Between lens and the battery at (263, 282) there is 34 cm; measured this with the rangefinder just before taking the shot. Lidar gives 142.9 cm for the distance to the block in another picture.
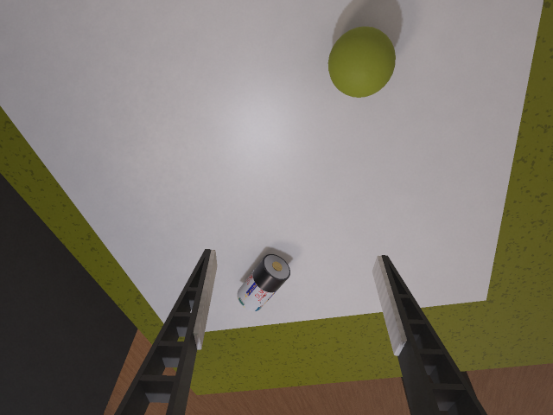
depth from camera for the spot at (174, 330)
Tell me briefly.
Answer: 10.7 cm.
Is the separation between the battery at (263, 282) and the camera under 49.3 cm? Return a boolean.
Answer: true
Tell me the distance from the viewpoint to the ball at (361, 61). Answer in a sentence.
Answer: The depth is 20.1 cm.
